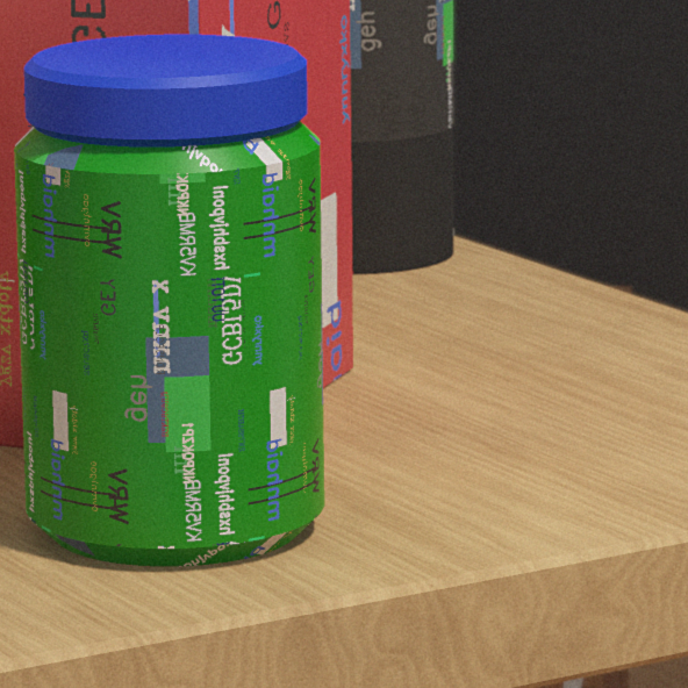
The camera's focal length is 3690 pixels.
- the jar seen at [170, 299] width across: 6.7 centimetres
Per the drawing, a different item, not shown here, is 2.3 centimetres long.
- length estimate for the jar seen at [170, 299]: 12.1 centimetres
